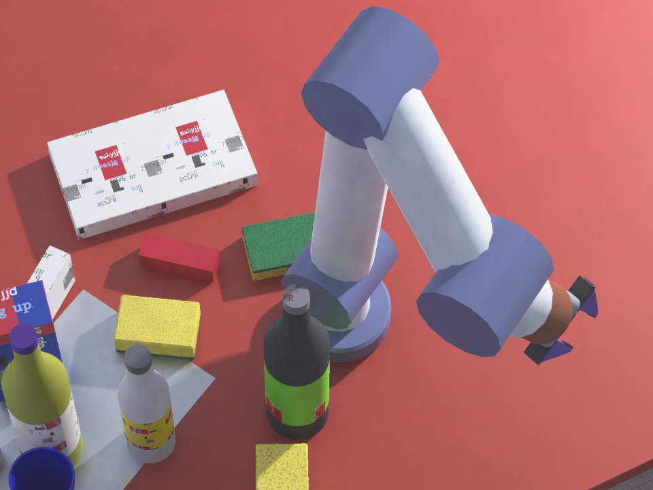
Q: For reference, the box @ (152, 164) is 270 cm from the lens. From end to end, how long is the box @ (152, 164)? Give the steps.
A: Depth = 270.0 cm, as given
Edges: (62, 191), (242, 136)
Size in the image = sqrt((242 - 62)^2 + (191 - 136)^2) = 188 px
Focal length ≈ 2140 px
Actual size = depth * size in the image / focal length = 270.0 * 188 / 2140 = 23.7 cm
